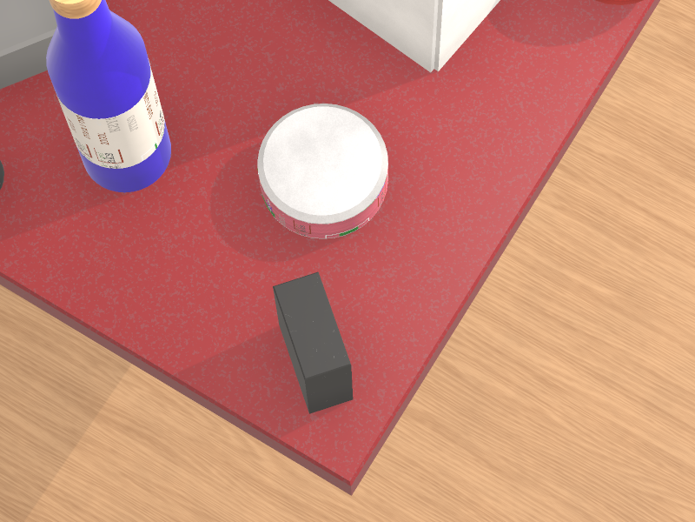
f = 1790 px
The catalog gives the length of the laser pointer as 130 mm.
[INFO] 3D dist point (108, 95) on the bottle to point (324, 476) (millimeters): 279
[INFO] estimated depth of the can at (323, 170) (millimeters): 1155
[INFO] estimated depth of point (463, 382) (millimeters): 1853
